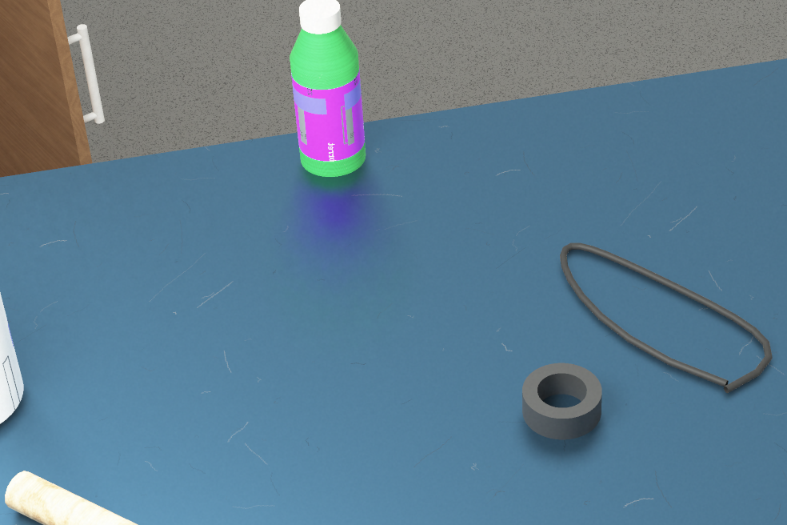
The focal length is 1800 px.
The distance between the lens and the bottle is 132.9 centimeters.
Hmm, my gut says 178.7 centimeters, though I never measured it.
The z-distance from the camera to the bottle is 132.9 centimeters.
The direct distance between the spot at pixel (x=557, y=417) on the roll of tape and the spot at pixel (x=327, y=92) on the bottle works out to 32.9 centimeters.
